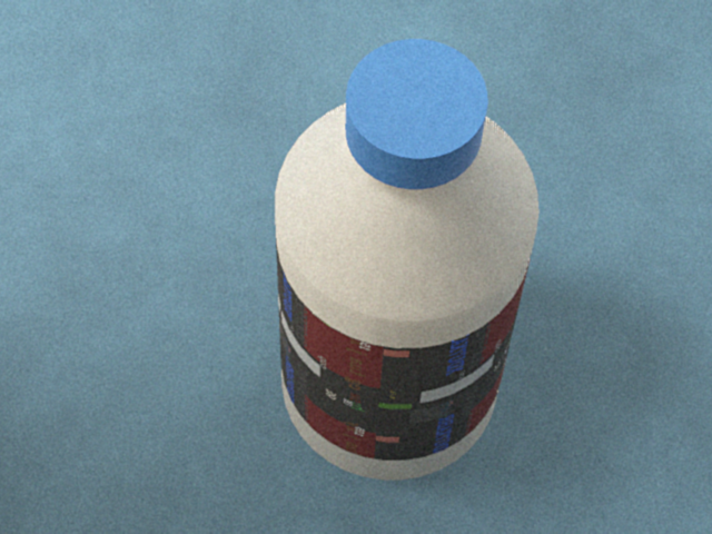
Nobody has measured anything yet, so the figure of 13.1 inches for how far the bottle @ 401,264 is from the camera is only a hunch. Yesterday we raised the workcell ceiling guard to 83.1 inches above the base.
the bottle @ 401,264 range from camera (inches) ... 15.2
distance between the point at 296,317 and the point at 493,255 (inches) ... 2.2
